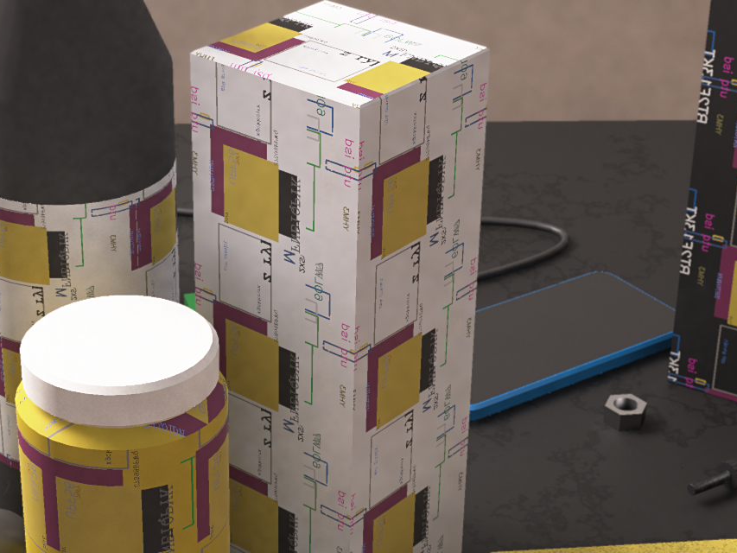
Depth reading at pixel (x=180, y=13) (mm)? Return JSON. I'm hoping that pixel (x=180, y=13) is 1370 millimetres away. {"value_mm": 1198}
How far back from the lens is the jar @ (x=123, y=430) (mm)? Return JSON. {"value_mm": 573}
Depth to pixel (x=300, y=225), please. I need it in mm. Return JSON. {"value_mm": 604}
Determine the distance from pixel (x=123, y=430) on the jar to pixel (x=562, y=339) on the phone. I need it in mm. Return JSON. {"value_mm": 319}
